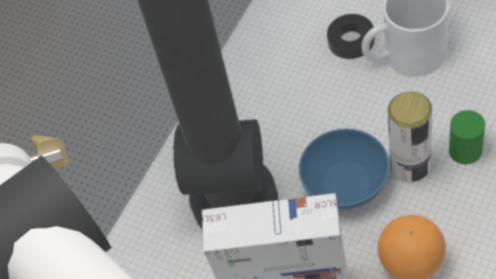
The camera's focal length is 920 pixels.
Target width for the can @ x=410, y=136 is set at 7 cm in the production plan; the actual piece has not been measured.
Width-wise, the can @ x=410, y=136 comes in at 5 cm.
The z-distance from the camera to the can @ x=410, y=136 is 110 cm.
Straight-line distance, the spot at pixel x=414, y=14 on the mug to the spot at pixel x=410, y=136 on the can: 27 cm.
